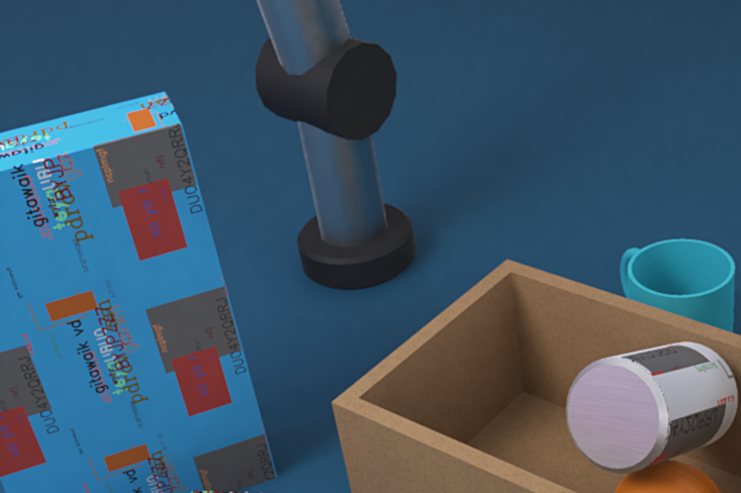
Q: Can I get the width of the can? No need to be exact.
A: 7 centimeters
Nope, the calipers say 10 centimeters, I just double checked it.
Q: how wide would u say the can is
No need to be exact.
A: 10 centimeters
